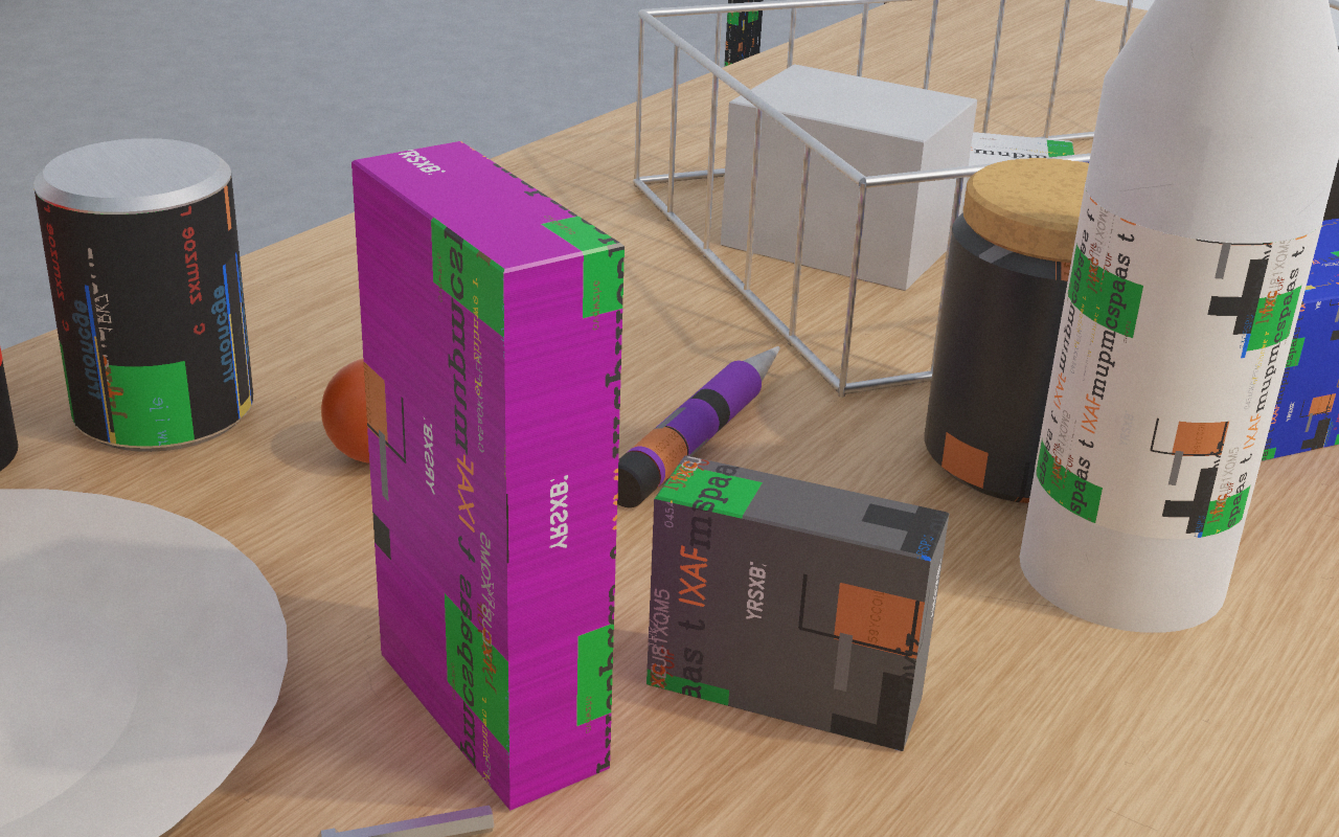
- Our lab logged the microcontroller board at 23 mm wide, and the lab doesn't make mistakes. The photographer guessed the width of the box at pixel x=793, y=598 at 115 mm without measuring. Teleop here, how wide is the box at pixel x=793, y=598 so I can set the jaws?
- 89 mm
